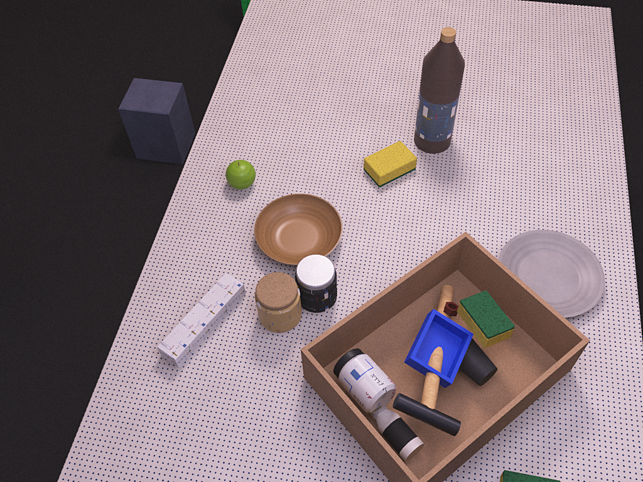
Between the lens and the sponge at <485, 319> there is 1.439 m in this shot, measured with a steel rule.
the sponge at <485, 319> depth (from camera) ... 1.439 m
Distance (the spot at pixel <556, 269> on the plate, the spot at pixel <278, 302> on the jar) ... 0.703 m
